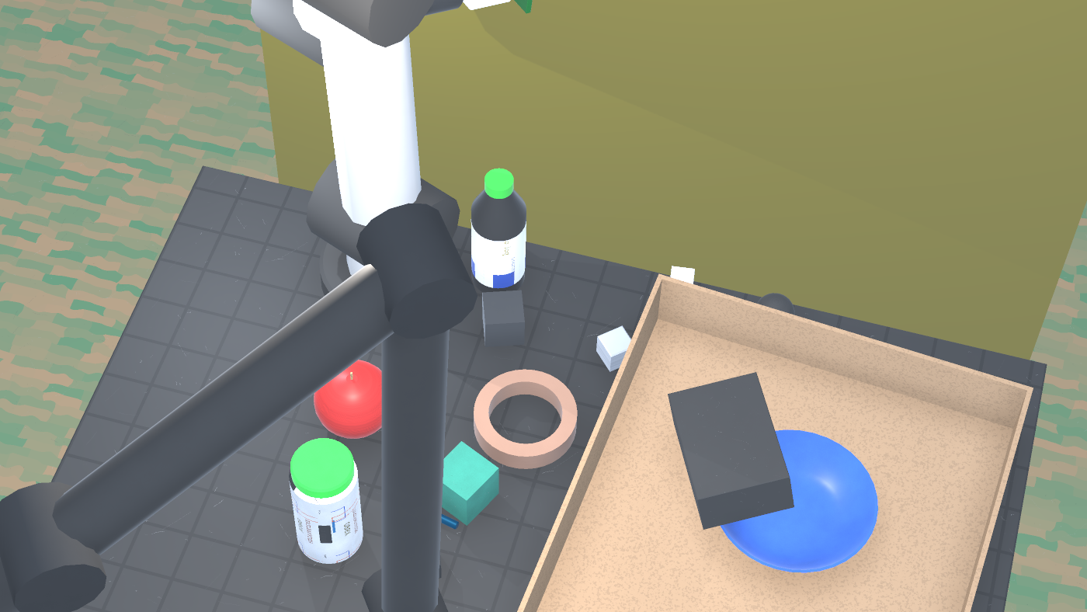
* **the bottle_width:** 0.06 m
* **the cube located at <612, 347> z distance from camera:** 2.29 m
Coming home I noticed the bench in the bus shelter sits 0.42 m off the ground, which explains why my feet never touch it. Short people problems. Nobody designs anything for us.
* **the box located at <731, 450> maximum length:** 0.15 m
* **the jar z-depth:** 2.06 m
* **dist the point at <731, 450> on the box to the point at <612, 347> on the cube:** 0.21 m
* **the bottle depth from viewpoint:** 2.27 m
